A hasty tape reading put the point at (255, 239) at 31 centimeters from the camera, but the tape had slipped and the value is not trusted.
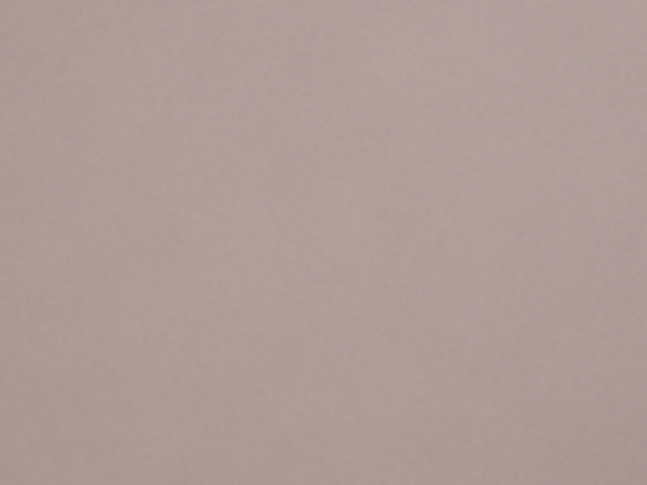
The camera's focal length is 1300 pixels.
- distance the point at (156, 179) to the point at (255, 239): 2 centimeters
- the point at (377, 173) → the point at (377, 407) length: 4 centimeters
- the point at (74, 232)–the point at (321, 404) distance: 6 centimeters
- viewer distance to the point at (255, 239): 24 centimeters
